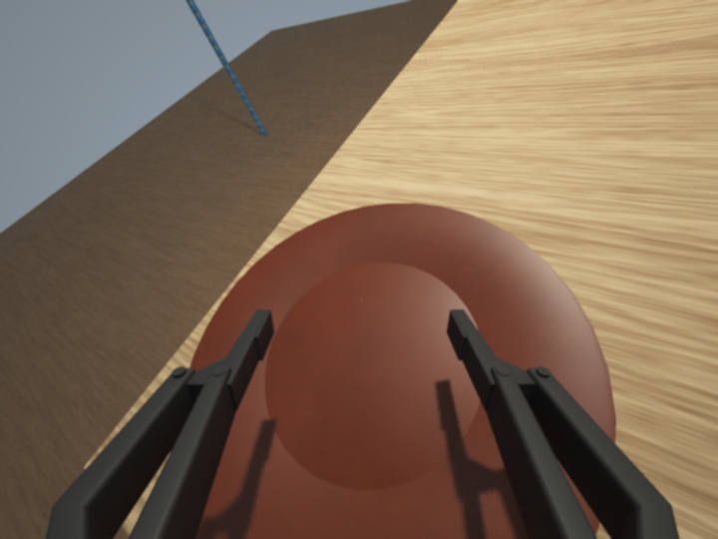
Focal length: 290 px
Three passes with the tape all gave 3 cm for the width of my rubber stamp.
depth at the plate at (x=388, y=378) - 18 cm
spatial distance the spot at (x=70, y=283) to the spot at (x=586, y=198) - 283 cm
